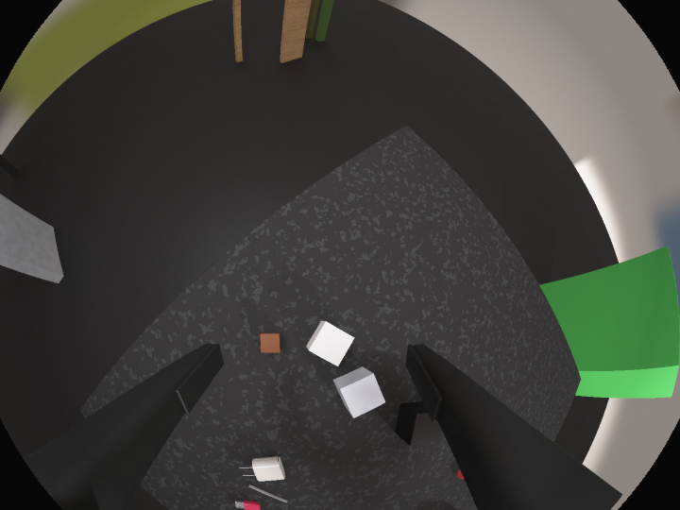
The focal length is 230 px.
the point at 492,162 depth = 150.1 centimetres
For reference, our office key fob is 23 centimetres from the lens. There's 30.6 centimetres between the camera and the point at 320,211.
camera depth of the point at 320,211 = 30.6 centimetres
